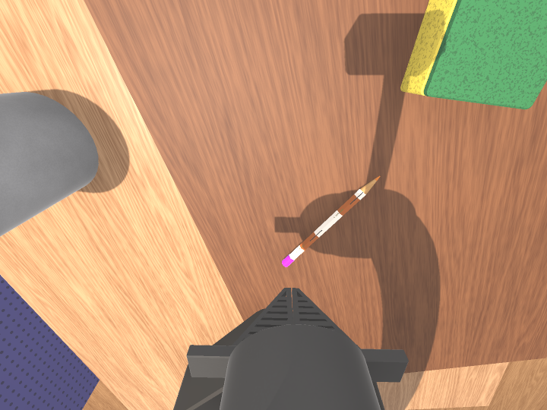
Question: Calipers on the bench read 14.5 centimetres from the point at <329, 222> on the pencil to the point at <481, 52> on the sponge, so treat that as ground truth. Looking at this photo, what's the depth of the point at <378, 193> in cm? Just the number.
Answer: 21.5

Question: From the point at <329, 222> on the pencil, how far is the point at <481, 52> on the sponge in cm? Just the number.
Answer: 14.5

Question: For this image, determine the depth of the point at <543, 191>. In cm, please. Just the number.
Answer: 20.9

